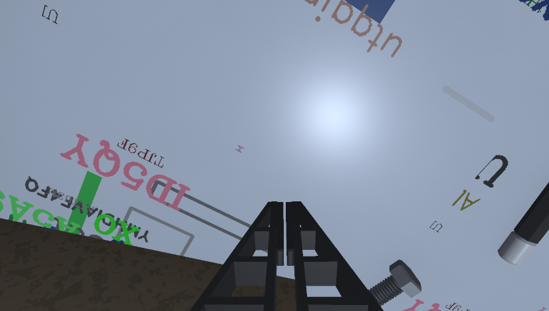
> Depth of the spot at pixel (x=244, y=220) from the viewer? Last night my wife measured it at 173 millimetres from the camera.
173 millimetres
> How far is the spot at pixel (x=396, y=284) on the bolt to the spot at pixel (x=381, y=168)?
about 69 millimetres
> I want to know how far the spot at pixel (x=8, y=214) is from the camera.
about 173 millimetres
